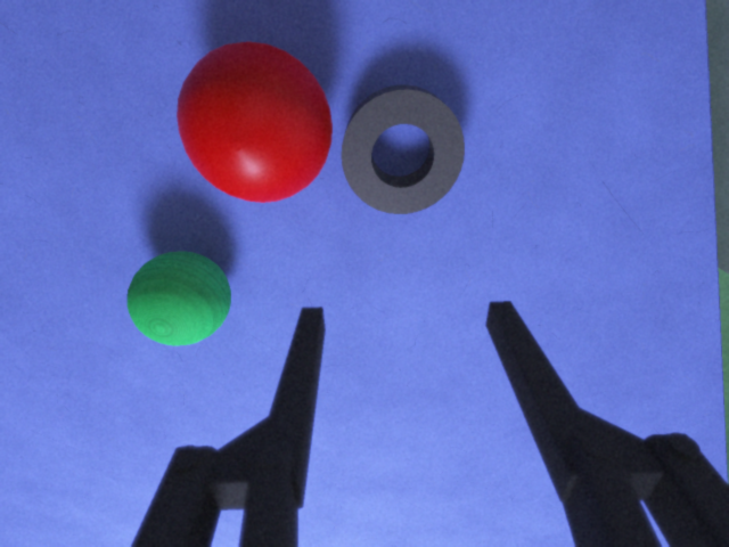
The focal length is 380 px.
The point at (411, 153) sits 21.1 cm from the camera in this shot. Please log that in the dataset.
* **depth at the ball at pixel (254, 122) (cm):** 14.2
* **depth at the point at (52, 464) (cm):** 37.9
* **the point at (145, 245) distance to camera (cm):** 24.4
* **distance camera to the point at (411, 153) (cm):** 21.1
